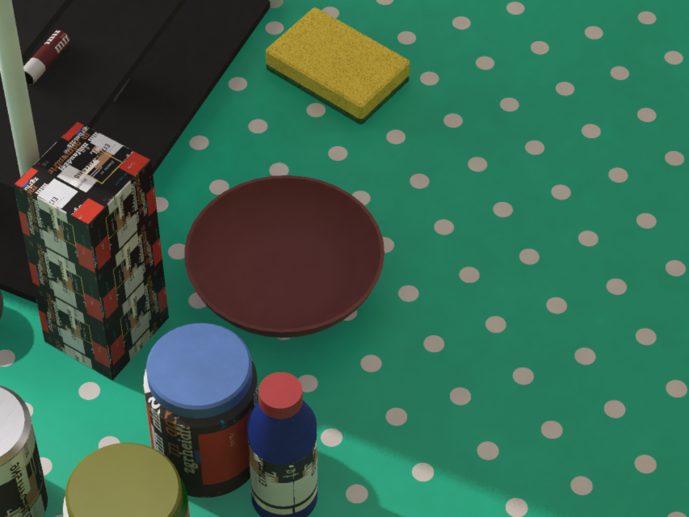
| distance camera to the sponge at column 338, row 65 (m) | 1.69 |
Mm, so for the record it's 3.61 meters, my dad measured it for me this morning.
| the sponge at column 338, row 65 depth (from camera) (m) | 3.61 |
